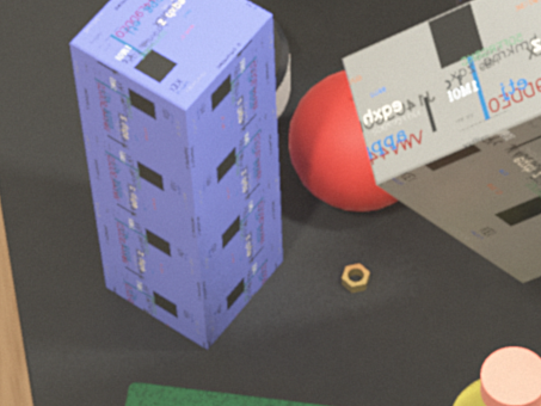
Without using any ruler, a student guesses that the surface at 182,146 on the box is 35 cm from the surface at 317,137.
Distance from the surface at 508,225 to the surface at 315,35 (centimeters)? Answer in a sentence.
From the surface at 315,35 to the surface at 508,225 it is 33.4 cm.
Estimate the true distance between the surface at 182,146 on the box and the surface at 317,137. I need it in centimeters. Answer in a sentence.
The distance from the surface at 182,146 on the box to the surface at 317,137 is 16.4 cm.
